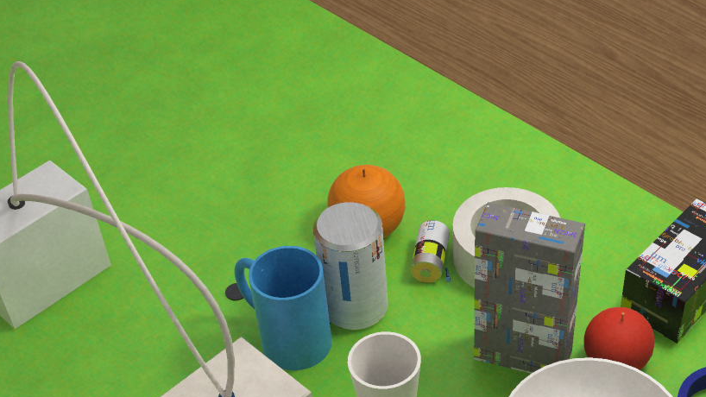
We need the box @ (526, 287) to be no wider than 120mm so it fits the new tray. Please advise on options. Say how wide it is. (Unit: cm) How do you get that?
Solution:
Depth ≈ 112.8 cm
Opposite edges: (474, 284), (577, 294)
Size in the image = √((577 - 474)² + (294 - 284)²) = 103 px
Focal length ≈ 1240 px
True size = depth × size in the image / focal length = 112.8 × 103 / 1240 = 9.4 cm
